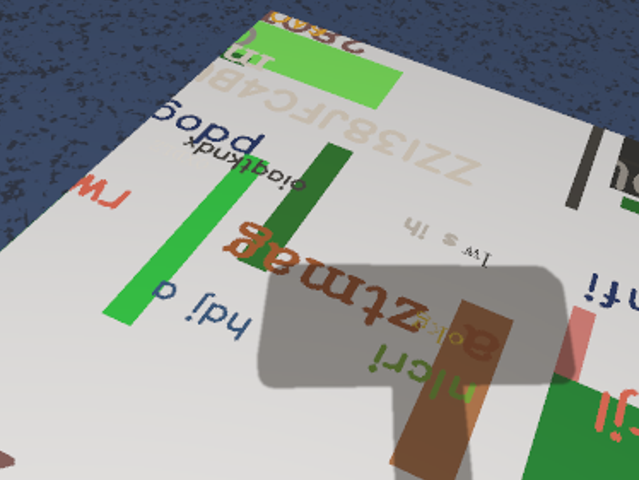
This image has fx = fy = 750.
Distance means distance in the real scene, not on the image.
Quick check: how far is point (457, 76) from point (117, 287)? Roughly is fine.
0.15 metres
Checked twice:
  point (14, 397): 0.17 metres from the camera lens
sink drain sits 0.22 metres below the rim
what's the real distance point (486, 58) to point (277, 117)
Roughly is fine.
0.09 metres
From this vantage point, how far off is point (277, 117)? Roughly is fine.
0.25 metres
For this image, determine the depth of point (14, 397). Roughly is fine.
0.17 metres
